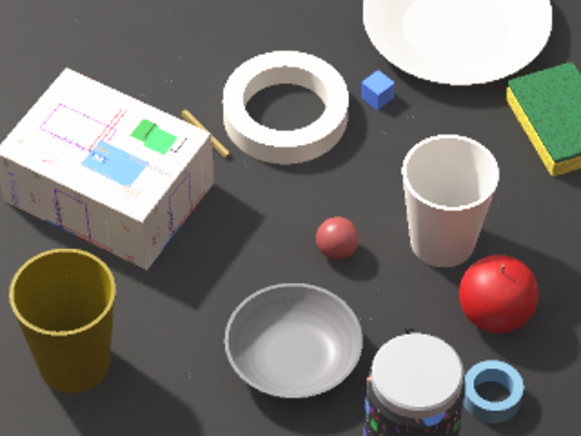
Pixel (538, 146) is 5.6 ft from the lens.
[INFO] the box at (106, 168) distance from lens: 5.3 ft.
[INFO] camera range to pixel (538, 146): 5.6 ft.
